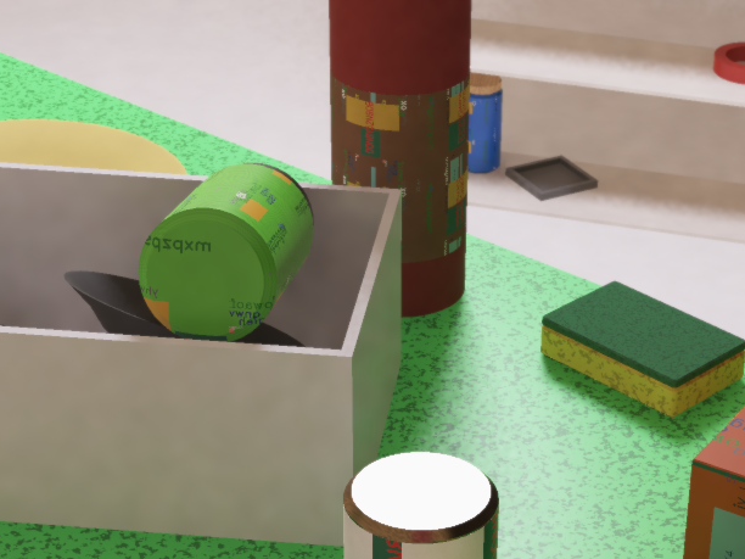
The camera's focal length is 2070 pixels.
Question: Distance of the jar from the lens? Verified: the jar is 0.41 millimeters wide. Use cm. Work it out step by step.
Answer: 0.41 millimeters can't be right, so I'll go by the picture.
Actual size ≈ 7.1 cm
Edge pixels: (181, 204), (277, 300)
Apparent size = √((277 − 181)² + (300 − 204)²) = 136 px
Depth = focal length × actual size ÷ apparent size = 2070 × 7.1 ÷ 136 = 108.1 cm
